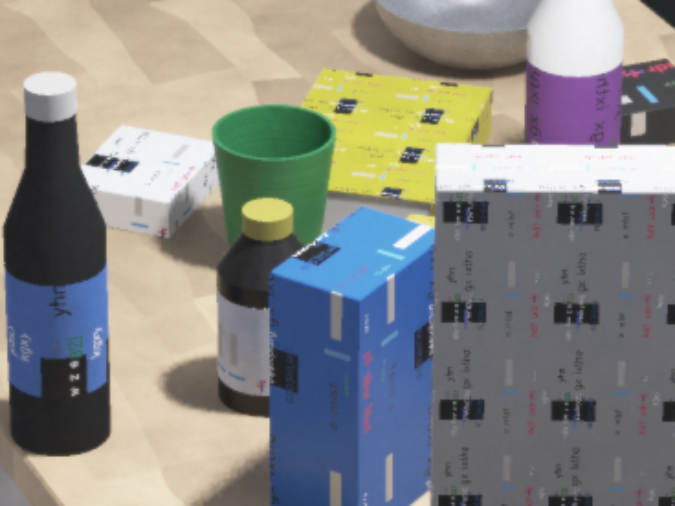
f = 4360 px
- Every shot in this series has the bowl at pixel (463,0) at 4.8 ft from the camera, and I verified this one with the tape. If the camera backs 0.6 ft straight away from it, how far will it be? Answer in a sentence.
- That comes to 5.4 ft.
